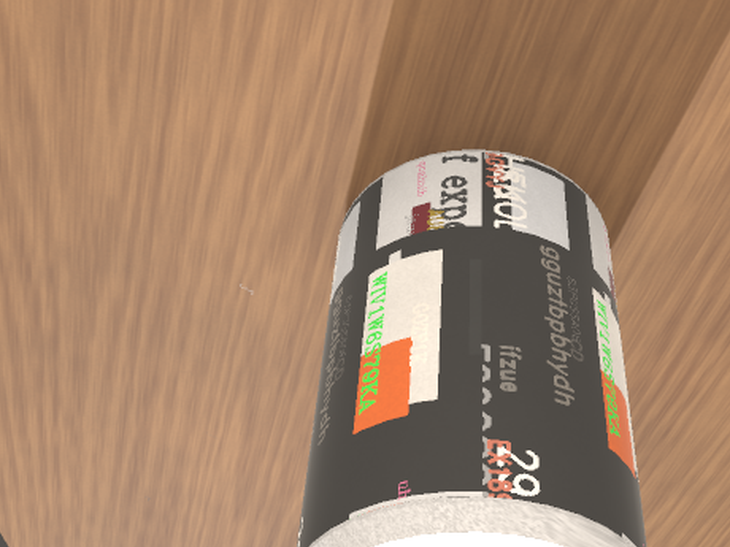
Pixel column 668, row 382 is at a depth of 330 mm.
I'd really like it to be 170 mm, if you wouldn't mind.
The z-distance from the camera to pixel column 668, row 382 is 330 mm.
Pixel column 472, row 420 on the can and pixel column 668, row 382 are 145 mm apart.
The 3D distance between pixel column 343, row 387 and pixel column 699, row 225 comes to 114 mm.
